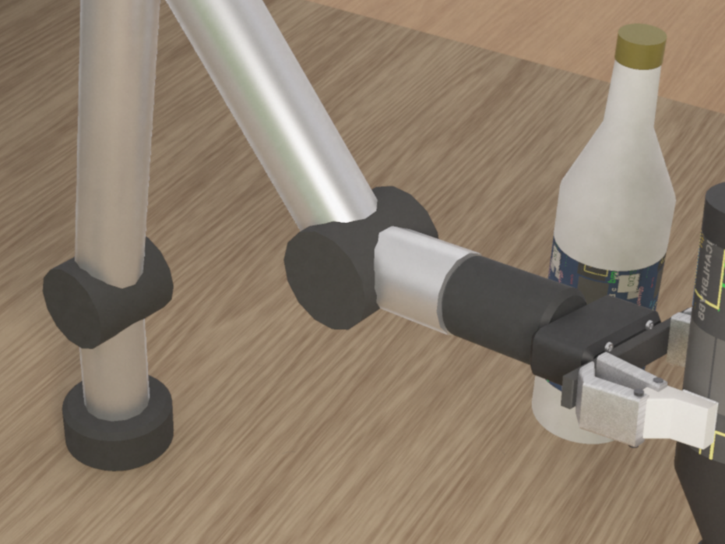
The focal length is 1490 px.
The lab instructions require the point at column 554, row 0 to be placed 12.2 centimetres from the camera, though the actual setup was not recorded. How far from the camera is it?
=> 328.9 centimetres
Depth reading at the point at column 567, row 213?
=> 97.1 centimetres
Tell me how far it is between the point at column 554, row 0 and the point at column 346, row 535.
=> 247.9 centimetres
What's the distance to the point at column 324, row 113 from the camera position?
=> 78.1 centimetres
